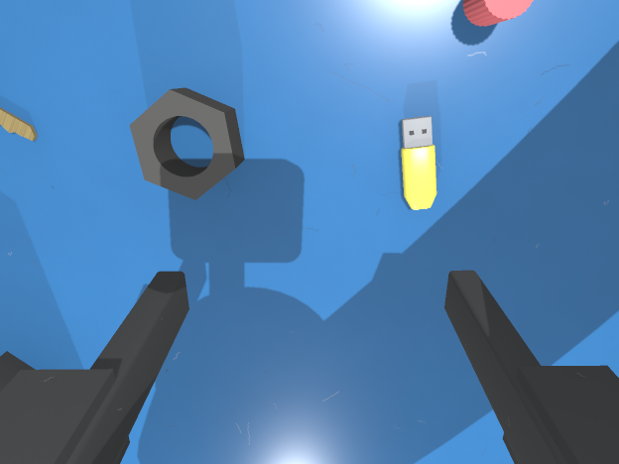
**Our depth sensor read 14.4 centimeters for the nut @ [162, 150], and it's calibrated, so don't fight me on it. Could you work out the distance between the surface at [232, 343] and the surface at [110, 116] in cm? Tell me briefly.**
Measured point to point, the surface at [232, 343] and the surface at [110, 116] are 9.2 centimeters apart.

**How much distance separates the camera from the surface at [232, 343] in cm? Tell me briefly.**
Relative to the camera, the surface at [232, 343] sits at a depth of 17.7 centimeters.

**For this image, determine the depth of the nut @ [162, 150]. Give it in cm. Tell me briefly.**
Measured from the camera, the nut @ [162, 150] is 14.4 centimeters away.

